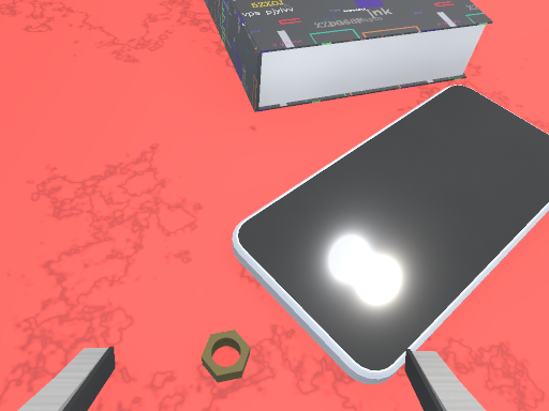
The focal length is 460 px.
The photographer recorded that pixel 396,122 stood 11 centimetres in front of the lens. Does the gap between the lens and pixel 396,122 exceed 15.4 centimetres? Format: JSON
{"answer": false}

